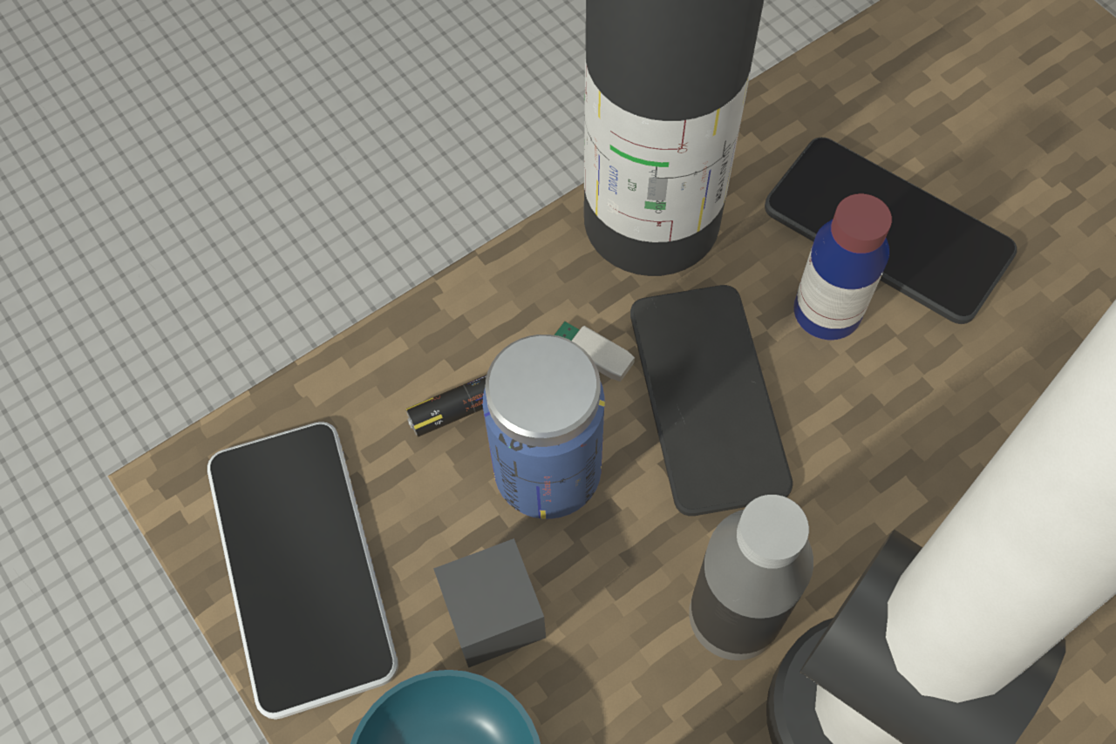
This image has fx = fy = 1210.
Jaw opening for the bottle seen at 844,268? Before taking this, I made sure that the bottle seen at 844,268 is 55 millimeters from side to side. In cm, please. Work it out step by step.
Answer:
Physical span = 5.5 cm (as stated)
There's nothing to calculate: the width is 5.5 cm.
